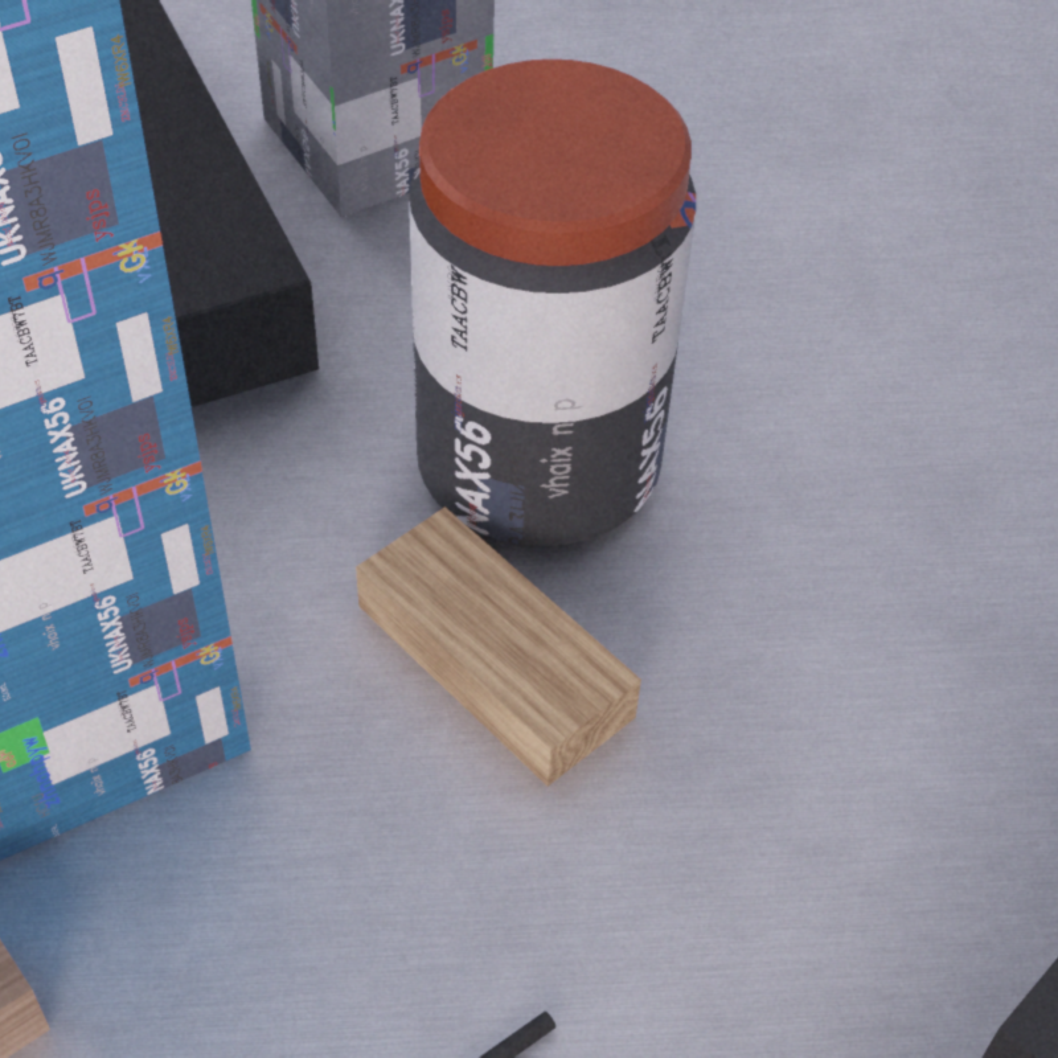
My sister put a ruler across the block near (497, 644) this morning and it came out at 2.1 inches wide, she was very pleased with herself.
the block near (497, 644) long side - 4.6 inches.
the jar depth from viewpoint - 24 inches.
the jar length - 7.6 inches.
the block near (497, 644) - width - 2.1 inches.
